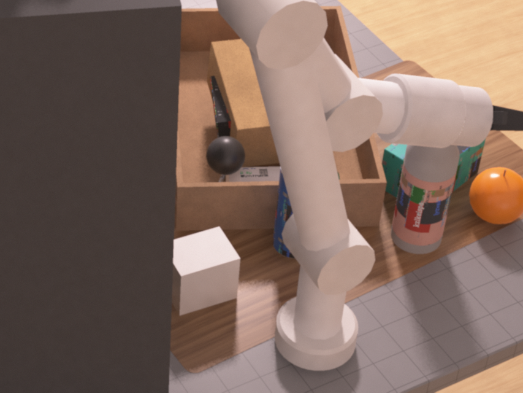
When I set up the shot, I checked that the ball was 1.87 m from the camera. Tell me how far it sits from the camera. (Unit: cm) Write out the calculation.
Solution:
Distance from the camera ≈ 187.0 cm (your figure)
No estimate is needed, so the answer is 187.0 cm.
